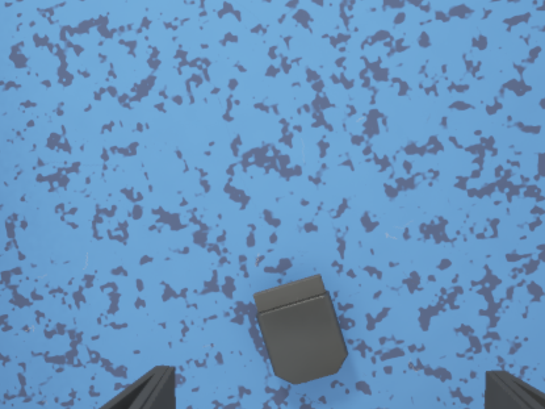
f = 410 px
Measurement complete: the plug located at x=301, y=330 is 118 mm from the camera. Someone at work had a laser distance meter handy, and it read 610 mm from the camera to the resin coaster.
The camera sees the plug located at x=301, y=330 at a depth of 118 mm.
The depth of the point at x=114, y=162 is 127 mm.
